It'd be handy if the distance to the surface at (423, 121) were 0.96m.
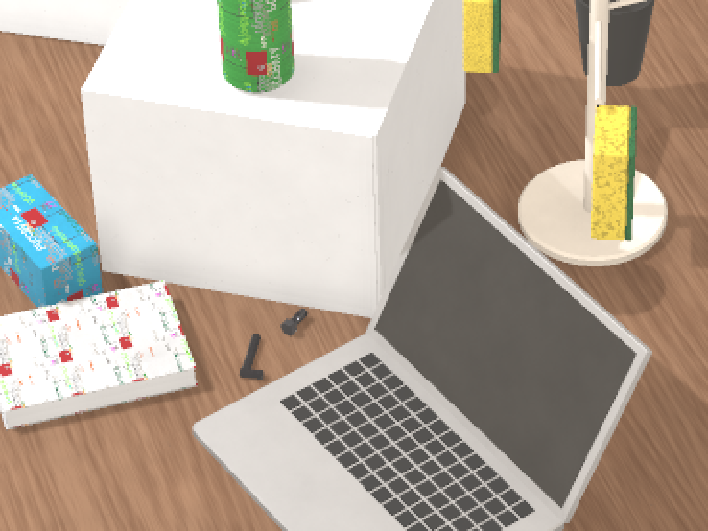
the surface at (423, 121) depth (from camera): 3.06m
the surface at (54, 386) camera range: 2.93m
